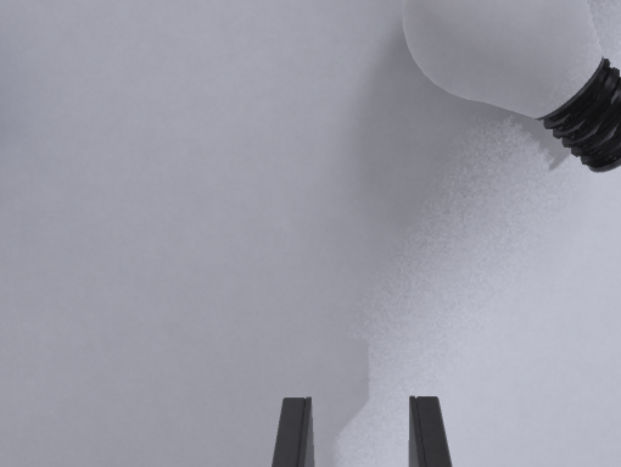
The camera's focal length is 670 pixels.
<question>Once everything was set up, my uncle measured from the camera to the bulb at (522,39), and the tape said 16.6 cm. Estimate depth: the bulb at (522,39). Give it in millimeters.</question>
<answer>It's 166 mm.</answer>
